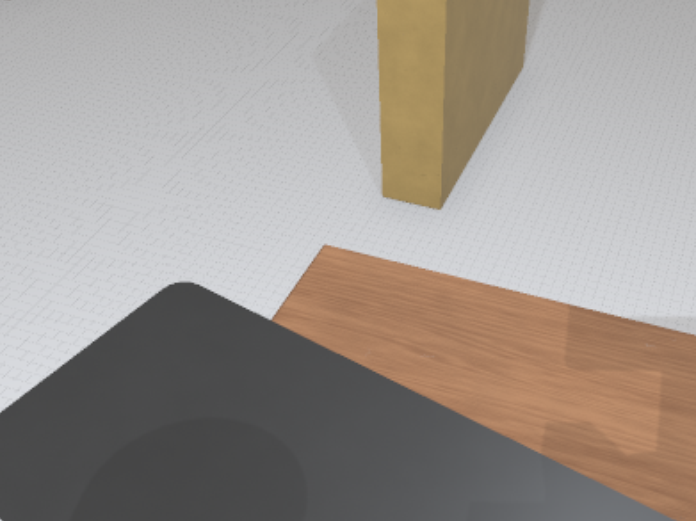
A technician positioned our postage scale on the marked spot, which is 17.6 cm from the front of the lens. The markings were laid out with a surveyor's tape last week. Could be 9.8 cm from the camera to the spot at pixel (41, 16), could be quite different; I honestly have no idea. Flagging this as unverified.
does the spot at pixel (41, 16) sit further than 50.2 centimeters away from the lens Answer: Yes.
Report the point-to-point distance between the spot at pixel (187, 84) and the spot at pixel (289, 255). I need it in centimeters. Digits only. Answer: 56.4
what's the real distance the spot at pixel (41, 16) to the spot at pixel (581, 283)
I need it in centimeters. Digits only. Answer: 133.6
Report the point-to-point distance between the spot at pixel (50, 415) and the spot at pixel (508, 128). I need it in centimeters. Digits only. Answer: 141
